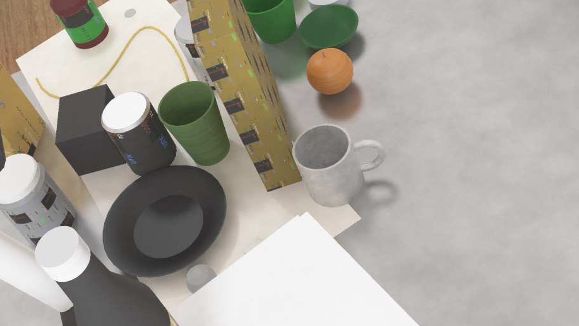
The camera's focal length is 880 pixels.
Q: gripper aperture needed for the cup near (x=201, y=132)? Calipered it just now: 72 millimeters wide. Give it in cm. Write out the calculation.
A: Real span: about 7.2 cm (given)
So the width is 7.2 cm.
